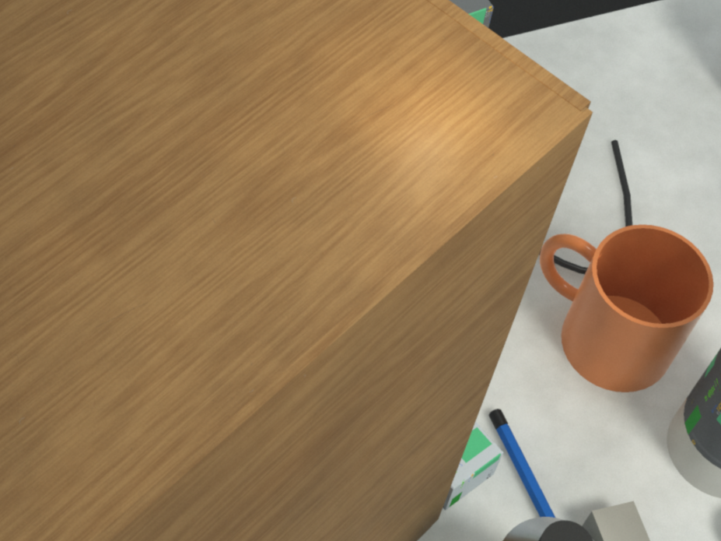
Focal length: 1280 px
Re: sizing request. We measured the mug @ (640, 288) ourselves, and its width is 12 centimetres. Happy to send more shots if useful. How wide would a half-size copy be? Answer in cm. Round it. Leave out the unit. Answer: 6
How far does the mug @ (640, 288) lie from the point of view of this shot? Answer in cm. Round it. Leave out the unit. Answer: 113
